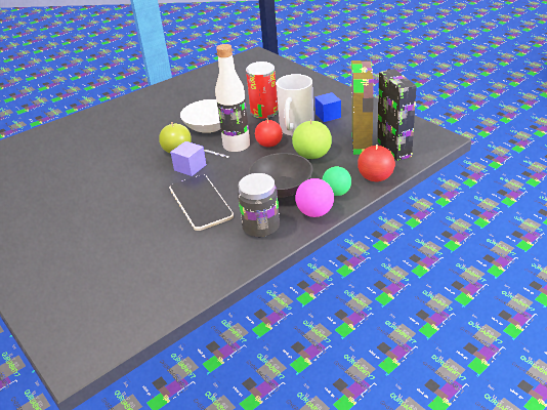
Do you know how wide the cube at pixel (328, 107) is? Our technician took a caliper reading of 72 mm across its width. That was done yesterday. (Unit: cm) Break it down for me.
Real span = 7.2 cm (from the question)
There's nothing to calculate: the width is 7.2 cm.
